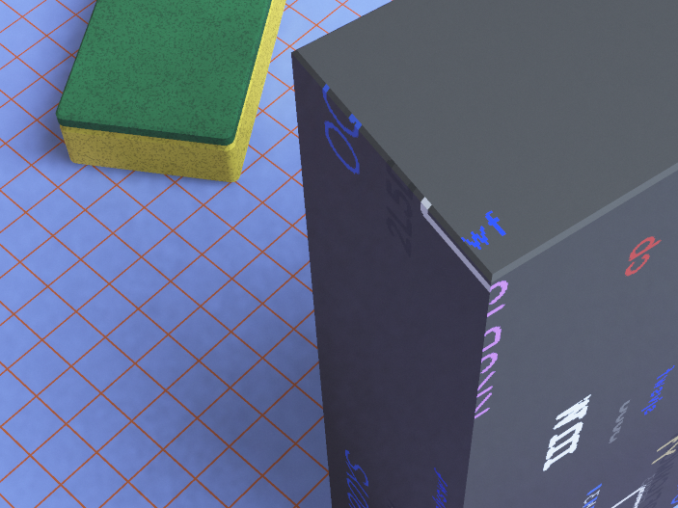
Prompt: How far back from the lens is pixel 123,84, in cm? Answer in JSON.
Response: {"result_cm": 47.9}

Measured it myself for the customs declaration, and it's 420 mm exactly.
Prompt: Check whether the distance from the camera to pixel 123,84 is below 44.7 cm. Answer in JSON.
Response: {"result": true}

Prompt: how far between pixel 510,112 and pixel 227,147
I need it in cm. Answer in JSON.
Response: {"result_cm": 22.2}

